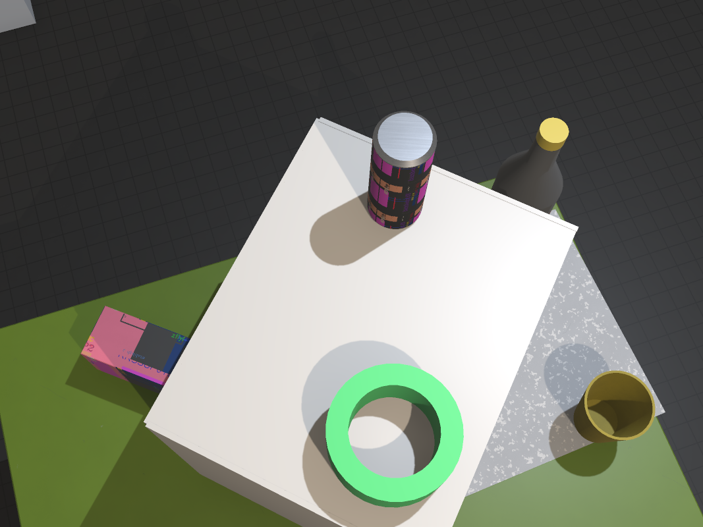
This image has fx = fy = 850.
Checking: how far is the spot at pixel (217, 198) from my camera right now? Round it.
185 cm
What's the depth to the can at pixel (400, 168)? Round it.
69 cm
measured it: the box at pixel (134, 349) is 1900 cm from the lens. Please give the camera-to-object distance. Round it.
1900 cm can't be right. It looks like about 102 cm.
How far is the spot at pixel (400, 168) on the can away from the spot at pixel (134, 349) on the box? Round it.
48 cm
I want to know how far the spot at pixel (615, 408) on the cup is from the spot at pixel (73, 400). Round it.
69 cm
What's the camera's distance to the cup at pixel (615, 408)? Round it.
107 cm
